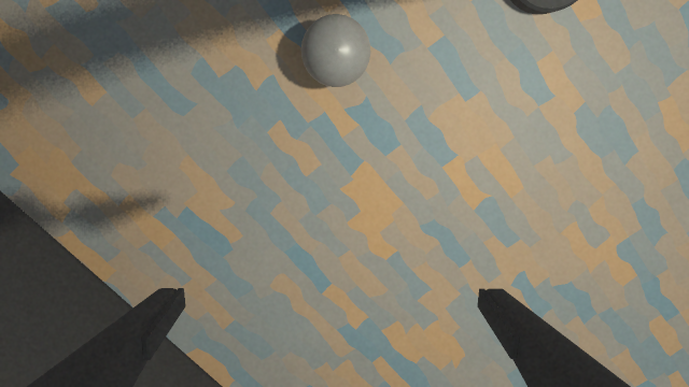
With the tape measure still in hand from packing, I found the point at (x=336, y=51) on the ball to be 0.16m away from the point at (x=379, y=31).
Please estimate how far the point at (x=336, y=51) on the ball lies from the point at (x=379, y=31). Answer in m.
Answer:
0.16m
